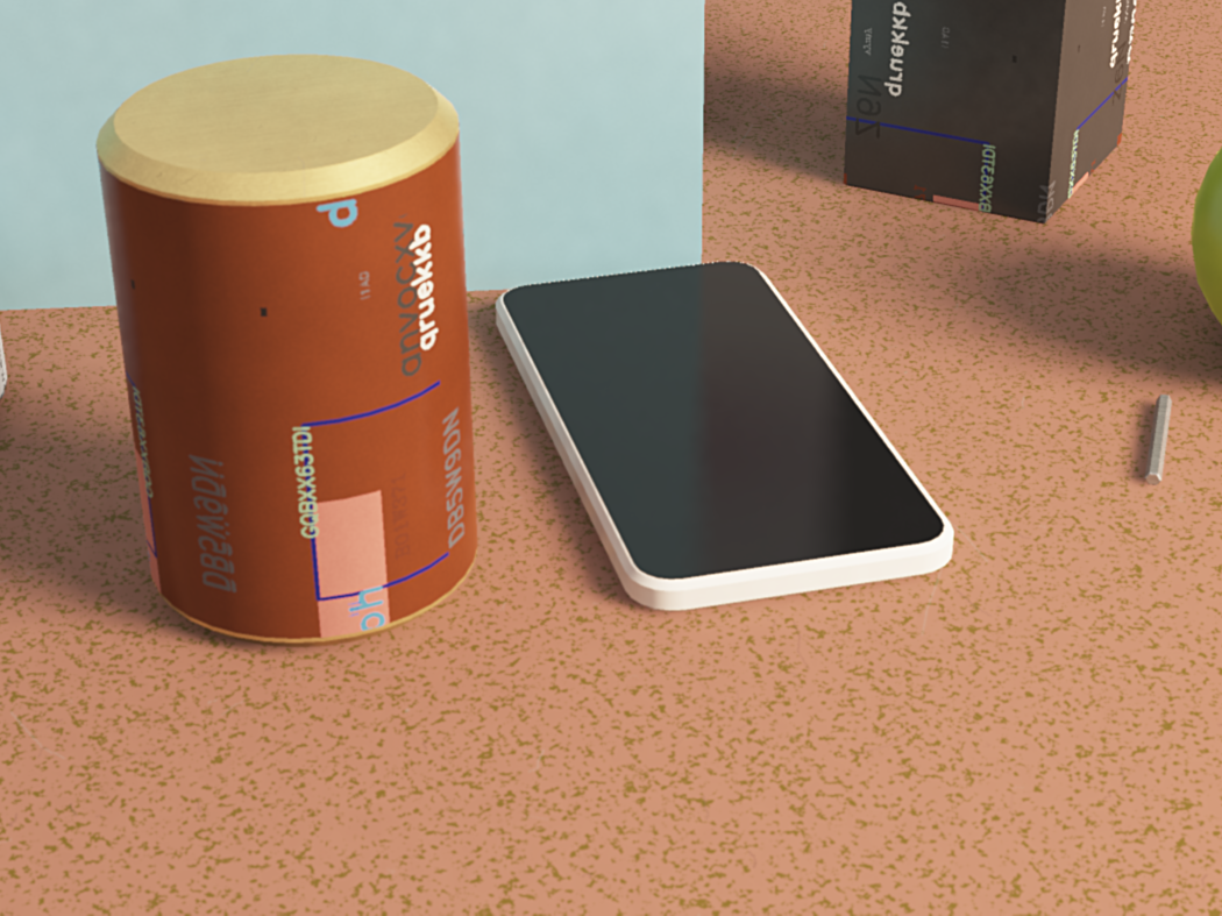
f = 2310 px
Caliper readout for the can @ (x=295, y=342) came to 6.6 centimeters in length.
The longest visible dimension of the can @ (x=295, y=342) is 6.6 centimeters.
